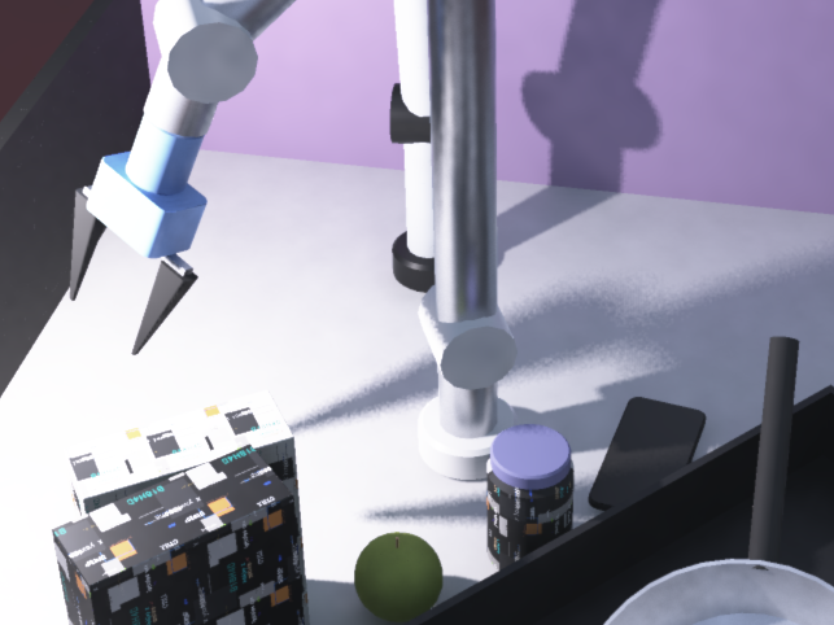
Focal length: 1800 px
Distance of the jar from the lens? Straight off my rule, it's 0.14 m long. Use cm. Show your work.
Real span ≈ 14.0 cm (given)
Opposite edges: (530, 424), (530, 553)
Span in pixels = 553 − 424 = 129 px
Distance from the camera = focal length × real span ÷ span in pixels = 1800 × 14.0 ÷ 129 = 195.3 cm
